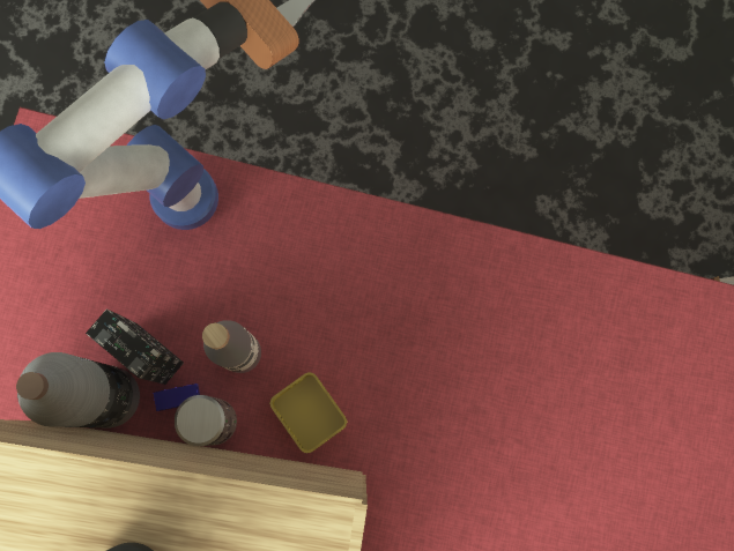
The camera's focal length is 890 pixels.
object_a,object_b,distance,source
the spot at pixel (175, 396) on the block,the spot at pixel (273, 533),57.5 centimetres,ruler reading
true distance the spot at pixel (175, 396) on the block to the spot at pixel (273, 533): 57.5 centimetres
